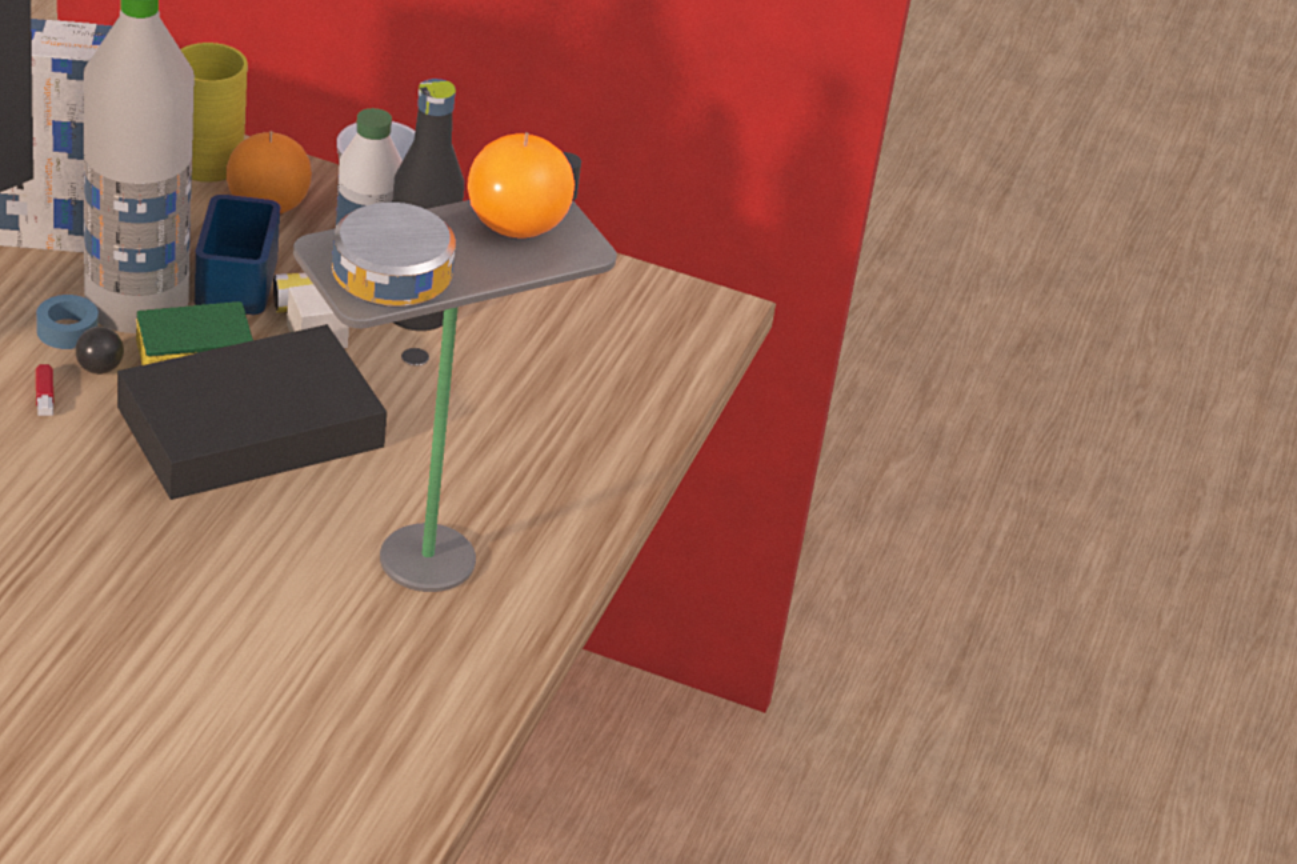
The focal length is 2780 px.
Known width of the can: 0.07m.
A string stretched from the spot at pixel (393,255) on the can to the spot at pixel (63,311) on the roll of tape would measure 0.46m.
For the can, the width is 0.07m.
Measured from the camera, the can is 1.63m away.
